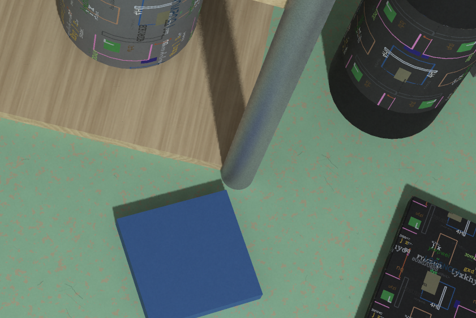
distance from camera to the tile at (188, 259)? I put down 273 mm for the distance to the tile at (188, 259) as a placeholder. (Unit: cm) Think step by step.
Real size: about 6.8 cm
Edge pixels: (132, 275), (244, 242)
Size in the image = sqrt((244 - 132)^2 + (275 - 242)^2) = 117 px
Focal length: about 1340 px
Distance = focal length * real size / size in the image = 1340 * 6.8 / 117 = 77.9 cm
